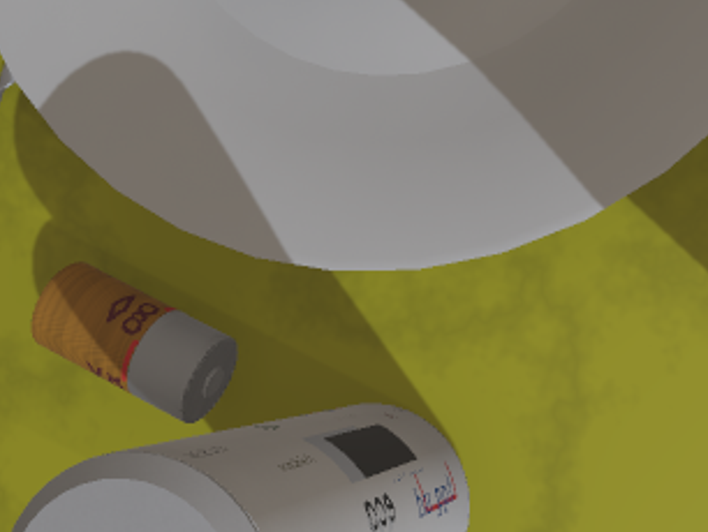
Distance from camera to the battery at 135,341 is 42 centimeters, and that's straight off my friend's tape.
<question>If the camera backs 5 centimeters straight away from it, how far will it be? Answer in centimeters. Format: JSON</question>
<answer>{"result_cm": 47}</answer>
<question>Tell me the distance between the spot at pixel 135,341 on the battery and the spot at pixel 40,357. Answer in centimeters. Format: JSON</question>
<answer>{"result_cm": 6.6}</answer>
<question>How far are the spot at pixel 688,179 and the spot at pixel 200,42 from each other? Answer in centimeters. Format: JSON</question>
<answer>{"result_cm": 17.6}</answer>
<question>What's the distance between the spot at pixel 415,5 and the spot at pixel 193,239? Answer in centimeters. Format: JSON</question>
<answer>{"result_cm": 11.5}</answer>
